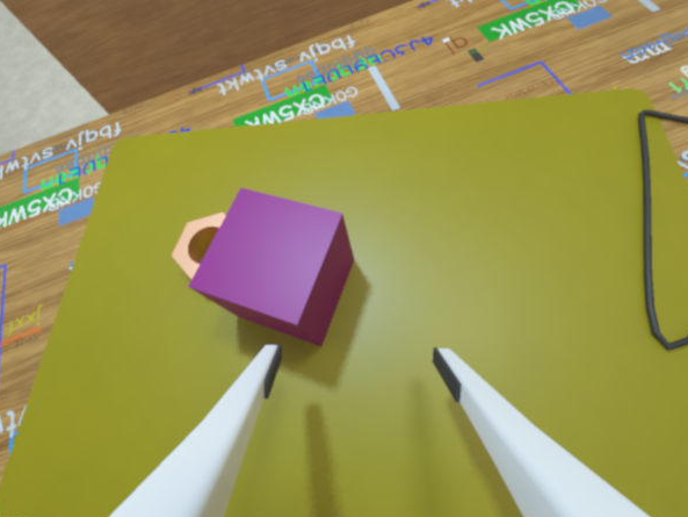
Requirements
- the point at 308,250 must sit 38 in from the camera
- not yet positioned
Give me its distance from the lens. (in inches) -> around 6.1 in
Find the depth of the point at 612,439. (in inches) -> around 6.3 in
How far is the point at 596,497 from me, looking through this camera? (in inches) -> around 2.6 in
